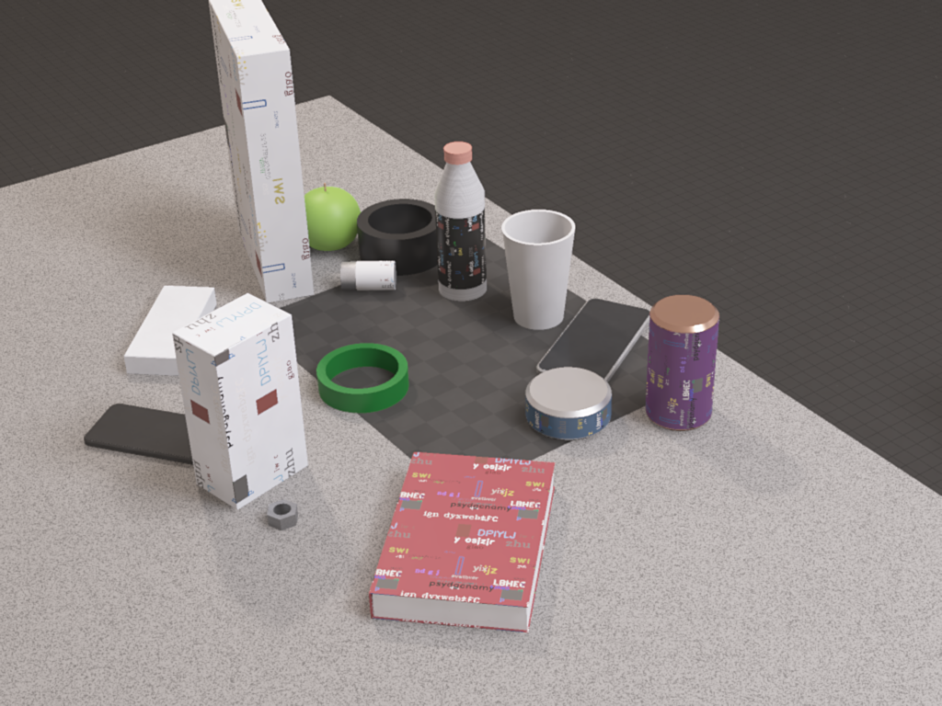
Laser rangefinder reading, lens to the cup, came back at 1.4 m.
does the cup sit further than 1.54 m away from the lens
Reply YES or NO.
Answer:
NO
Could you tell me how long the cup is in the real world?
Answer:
0.11 m end to end.
